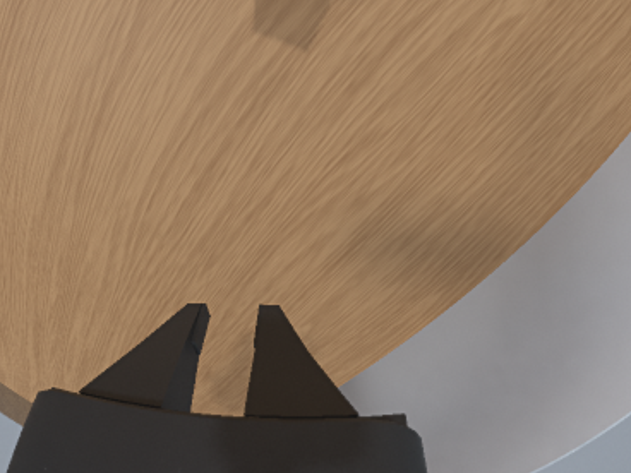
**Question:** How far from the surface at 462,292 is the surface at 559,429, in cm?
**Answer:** 26.4

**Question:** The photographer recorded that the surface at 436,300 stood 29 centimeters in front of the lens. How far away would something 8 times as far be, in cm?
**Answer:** 232

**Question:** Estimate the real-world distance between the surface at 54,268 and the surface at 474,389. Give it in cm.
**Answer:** 58.3

